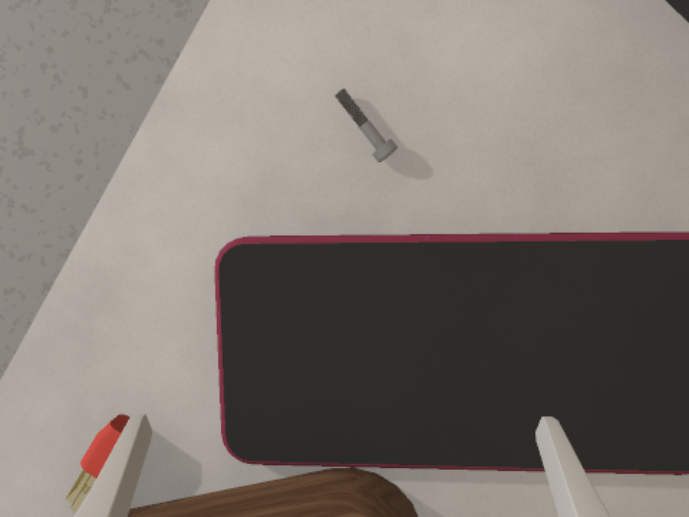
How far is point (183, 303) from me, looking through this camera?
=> 0.181 meters
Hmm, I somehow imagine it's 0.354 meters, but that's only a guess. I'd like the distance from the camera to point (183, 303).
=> 0.181 meters
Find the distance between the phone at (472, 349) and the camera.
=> 0.167 meters
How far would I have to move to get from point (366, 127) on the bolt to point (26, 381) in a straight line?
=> 0.146 meters
